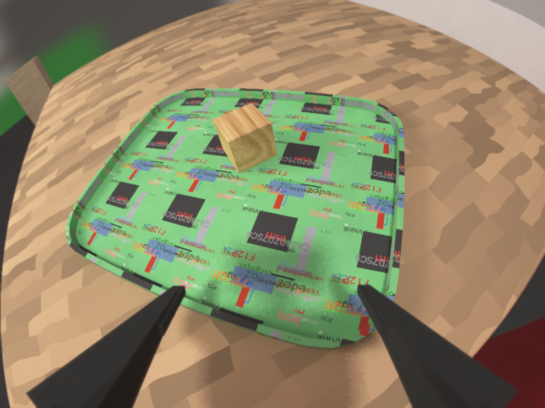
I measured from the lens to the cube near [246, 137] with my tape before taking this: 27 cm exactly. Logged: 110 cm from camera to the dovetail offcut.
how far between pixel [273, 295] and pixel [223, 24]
about 79.4 cm
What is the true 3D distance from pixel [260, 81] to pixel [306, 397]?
about 44.2 cm
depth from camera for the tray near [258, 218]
about 26.4 cm
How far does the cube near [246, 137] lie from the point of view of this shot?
27 cm
